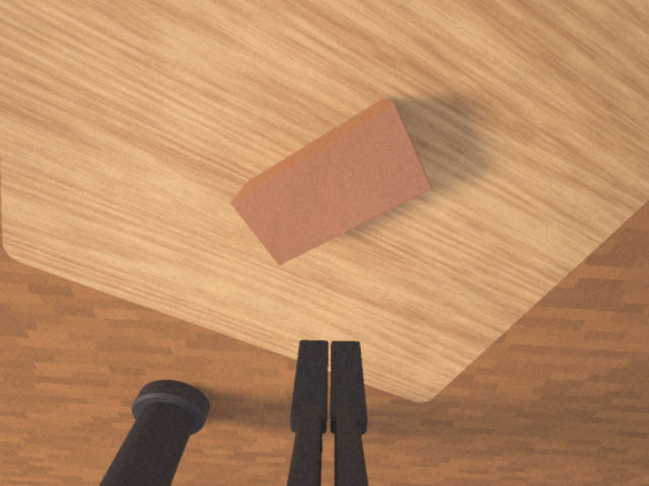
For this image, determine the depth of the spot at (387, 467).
About 46.3 centimetres from the camera.
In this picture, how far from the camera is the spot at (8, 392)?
I'd estimate 39.3 centimetres.
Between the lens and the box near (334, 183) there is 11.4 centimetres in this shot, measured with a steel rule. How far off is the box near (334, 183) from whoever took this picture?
The camera is 11.4 centimetres from the box near (334, 183).
